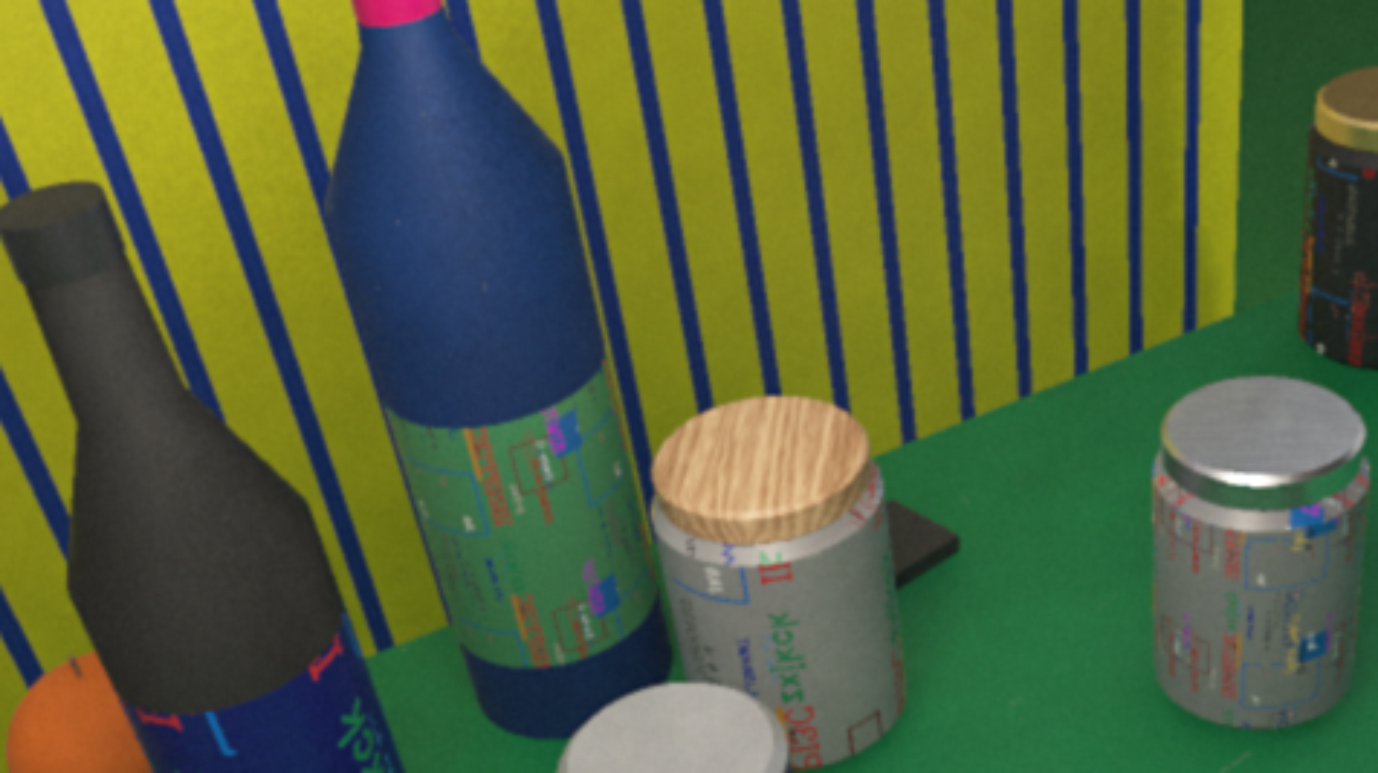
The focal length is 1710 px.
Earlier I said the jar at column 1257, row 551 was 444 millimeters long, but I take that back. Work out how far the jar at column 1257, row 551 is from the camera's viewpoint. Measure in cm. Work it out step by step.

Physical size ≈ 13.4 cm
Endpoints: (1260, 377), (1260, 728)
Size in the image = 728 - 377 = 351 px
Depth = focal length × physical size / size in the image = 1710 × 13.4 / 351 = 65.3 cm
